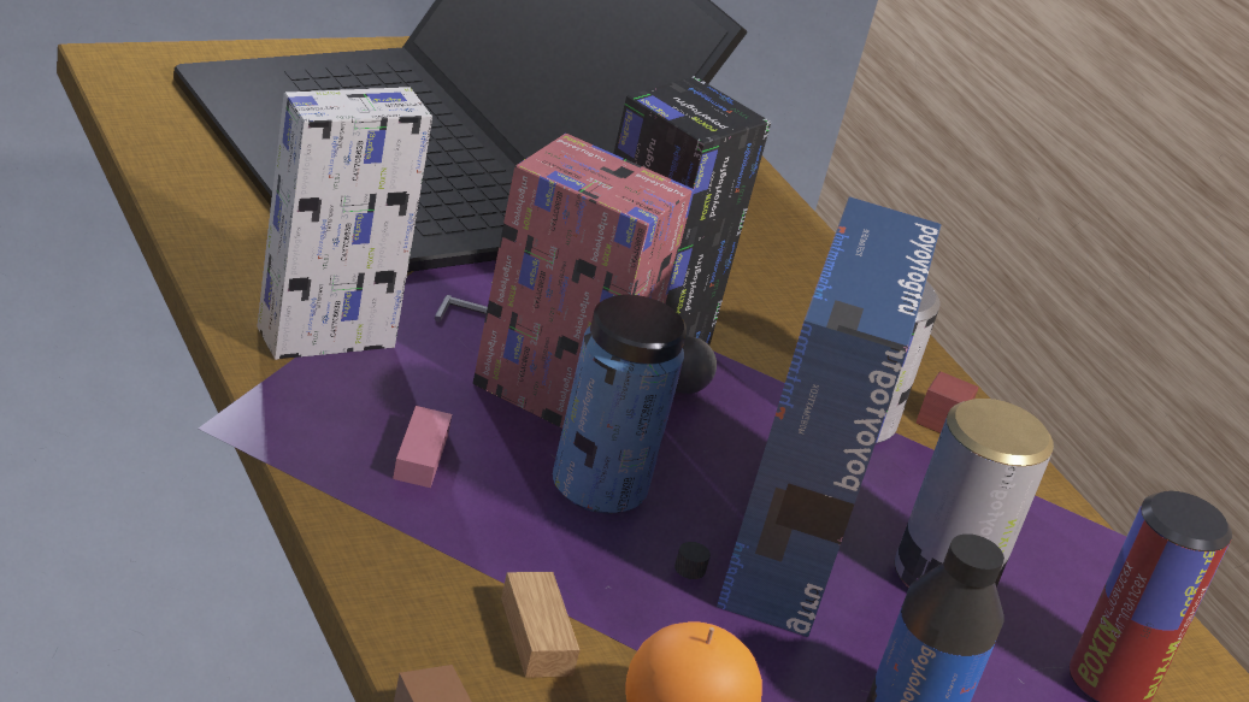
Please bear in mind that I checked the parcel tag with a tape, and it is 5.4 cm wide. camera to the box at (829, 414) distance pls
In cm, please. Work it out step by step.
Real size ≈ 5.8 cm
Edges: (780, 399), (878, 432)
Size in the image = √((878 − 780)² + (432 − 399)²) = 103 px
Focal length ≈ 2020 px
Depth = focal length × real size / size in the image = 2020 × 5.8 / 103 = 113.7 cm
